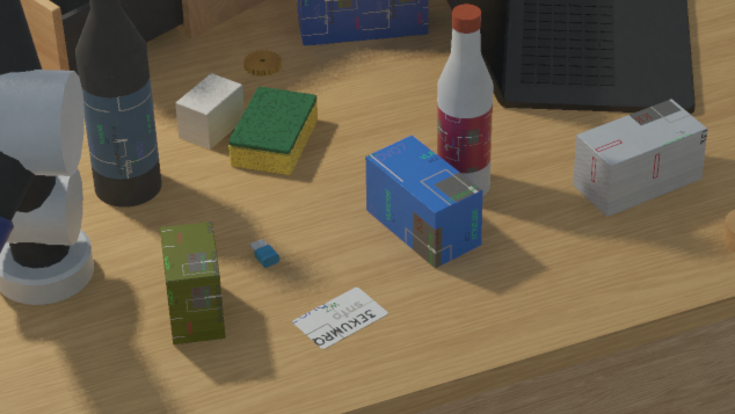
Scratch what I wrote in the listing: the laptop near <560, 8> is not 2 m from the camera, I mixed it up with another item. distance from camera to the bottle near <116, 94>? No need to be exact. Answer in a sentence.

It's about 2 m away.

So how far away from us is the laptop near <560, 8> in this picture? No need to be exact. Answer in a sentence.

I'd say 2.3 m.

